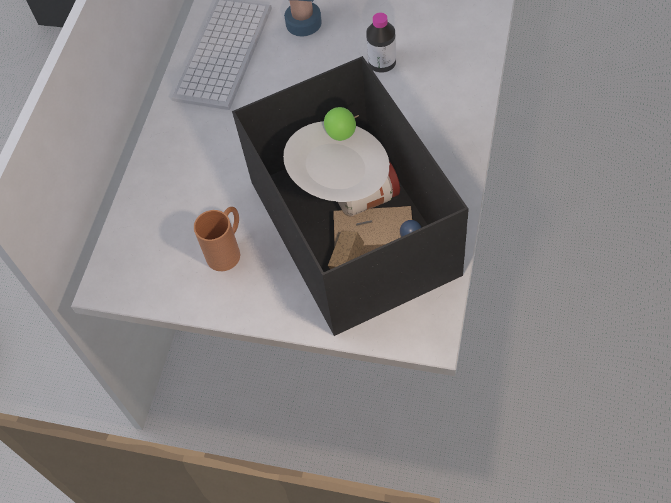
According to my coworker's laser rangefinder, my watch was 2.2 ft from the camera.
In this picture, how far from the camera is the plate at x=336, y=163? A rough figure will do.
5 ft
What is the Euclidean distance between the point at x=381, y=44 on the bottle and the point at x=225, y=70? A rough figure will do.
1 ft
